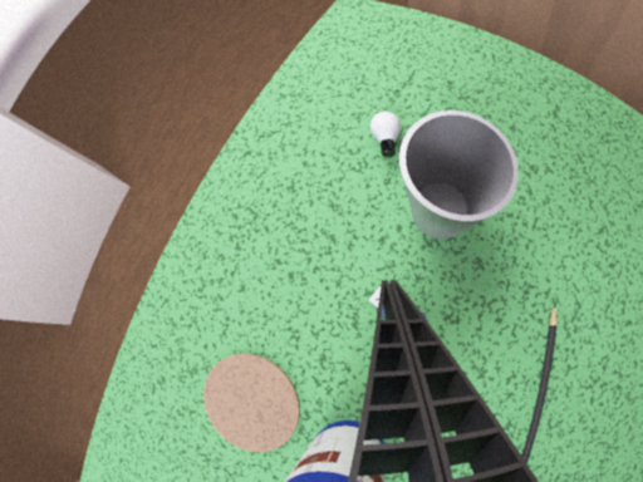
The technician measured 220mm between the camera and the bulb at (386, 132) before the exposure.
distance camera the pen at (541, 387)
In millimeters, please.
166
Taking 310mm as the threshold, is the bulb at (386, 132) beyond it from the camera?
No
